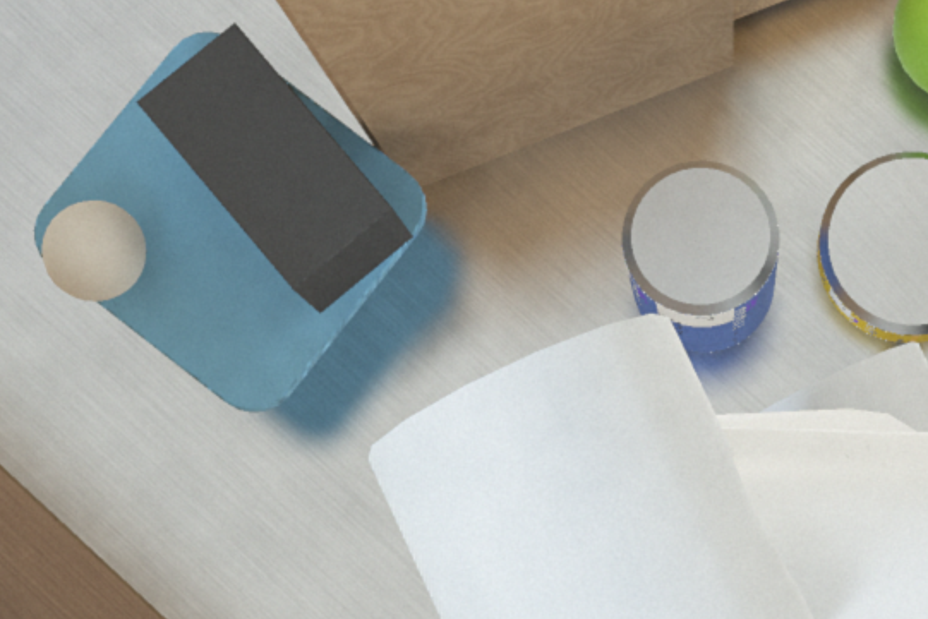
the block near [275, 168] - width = 5.1 cm
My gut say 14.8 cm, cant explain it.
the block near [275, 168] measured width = 5.1 cm
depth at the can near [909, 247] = 107.5 cm
